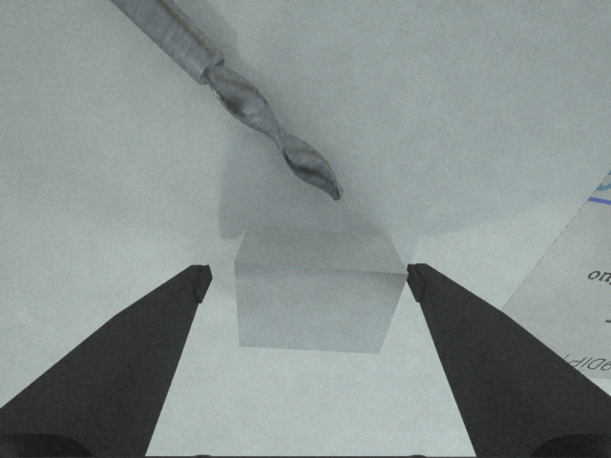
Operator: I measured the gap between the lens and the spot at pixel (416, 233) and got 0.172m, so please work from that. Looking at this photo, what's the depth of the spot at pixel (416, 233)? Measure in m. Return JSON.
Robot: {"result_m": 0.172}
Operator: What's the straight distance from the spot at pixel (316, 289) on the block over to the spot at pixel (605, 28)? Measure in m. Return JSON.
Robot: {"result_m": 0.179}
